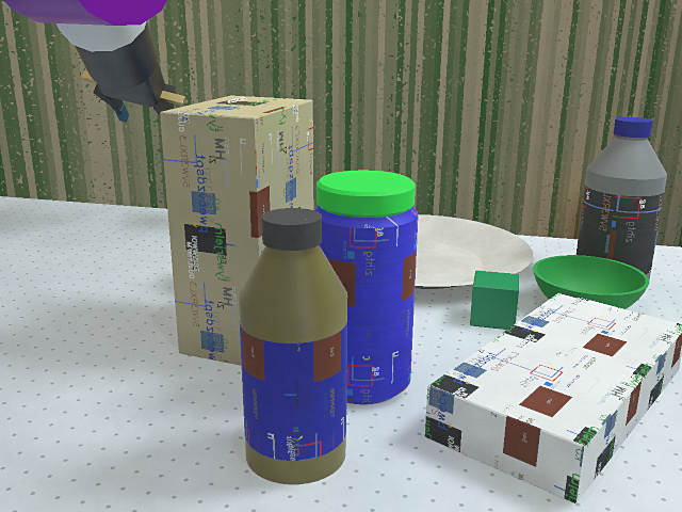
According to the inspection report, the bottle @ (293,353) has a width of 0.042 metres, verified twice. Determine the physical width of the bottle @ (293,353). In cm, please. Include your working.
Physical span ~ 4.2 cm (as stated)
Answer: 4.2 cm
